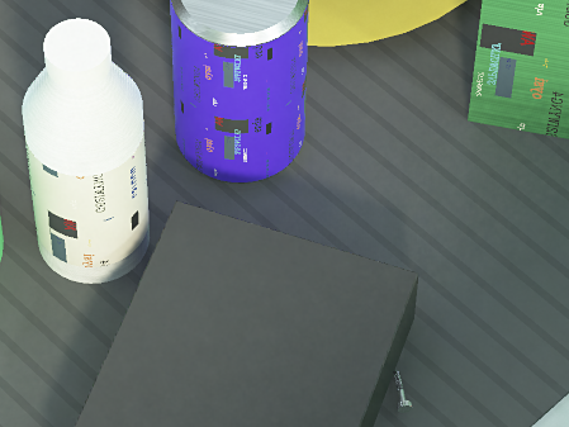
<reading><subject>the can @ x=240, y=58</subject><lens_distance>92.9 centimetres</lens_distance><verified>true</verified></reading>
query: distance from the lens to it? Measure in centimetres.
92.9 centimetres.

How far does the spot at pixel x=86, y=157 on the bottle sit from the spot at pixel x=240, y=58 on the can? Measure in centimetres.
6.9 centimetres.

